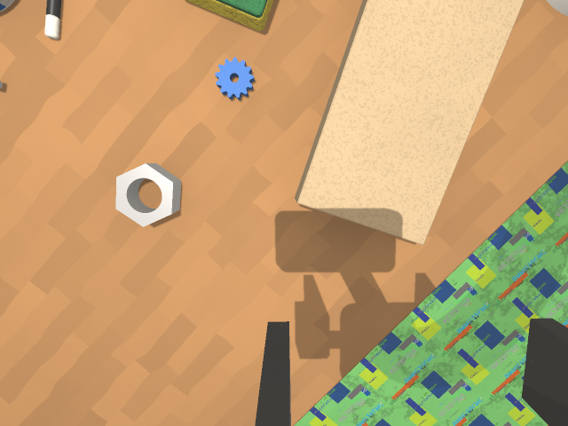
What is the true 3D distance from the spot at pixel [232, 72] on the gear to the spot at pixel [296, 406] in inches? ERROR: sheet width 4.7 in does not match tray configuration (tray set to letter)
10.6 in
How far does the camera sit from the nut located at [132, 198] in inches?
9.5 in
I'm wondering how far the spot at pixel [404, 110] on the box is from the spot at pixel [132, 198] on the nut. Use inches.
7.7 in
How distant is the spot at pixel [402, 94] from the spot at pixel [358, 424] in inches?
47.6 in
